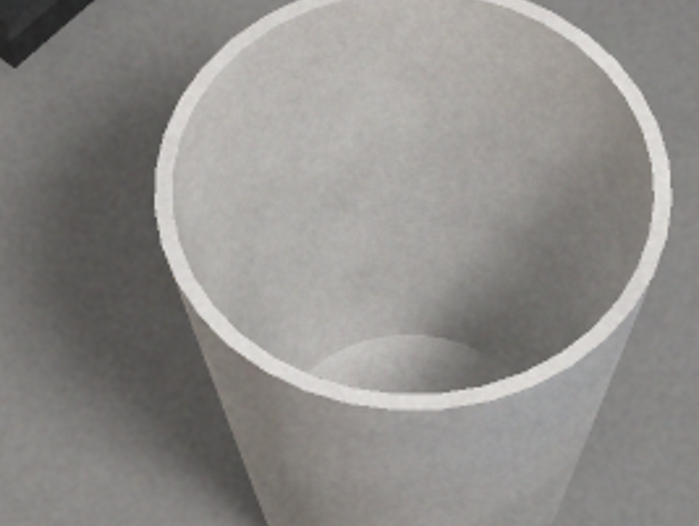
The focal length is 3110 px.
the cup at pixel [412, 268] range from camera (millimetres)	623
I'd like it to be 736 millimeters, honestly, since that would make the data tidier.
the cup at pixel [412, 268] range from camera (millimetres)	623
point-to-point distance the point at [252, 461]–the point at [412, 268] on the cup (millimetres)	63
